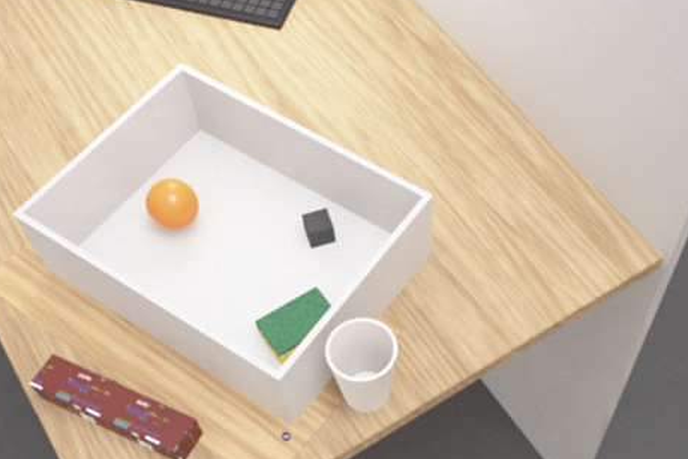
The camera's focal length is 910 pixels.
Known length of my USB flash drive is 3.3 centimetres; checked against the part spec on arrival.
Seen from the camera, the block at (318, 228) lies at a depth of 117.9 centimetres.
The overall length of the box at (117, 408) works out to 20.6 centimetres.
